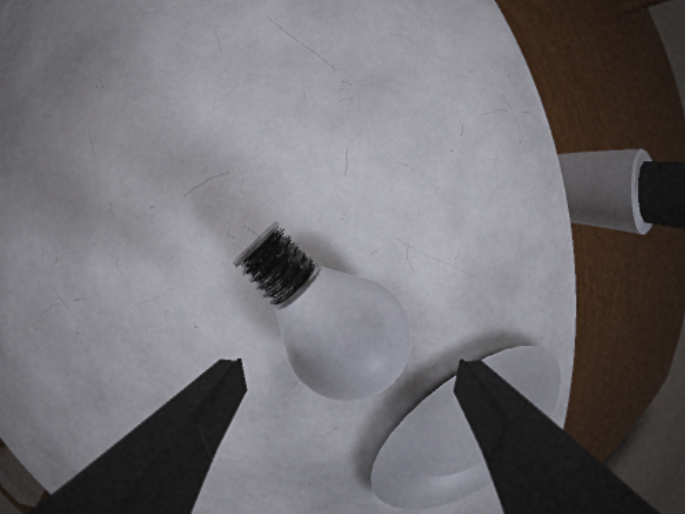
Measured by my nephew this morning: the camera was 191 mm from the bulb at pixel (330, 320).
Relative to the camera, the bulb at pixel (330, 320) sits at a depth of 191 mm.
